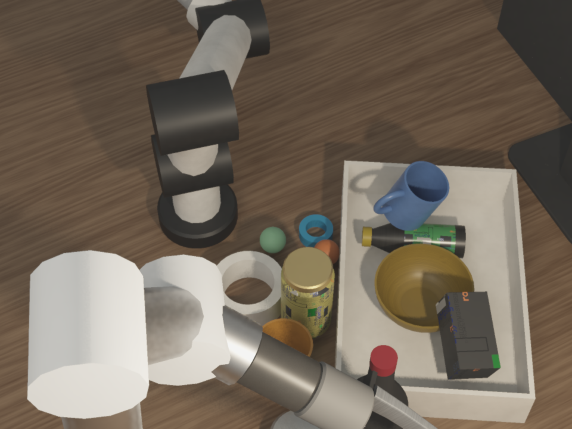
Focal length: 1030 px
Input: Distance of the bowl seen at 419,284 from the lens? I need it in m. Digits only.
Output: 1.523
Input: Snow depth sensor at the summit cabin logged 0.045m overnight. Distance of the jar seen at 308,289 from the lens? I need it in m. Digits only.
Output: 1.366
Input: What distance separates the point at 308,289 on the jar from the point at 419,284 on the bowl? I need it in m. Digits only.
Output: 0.229
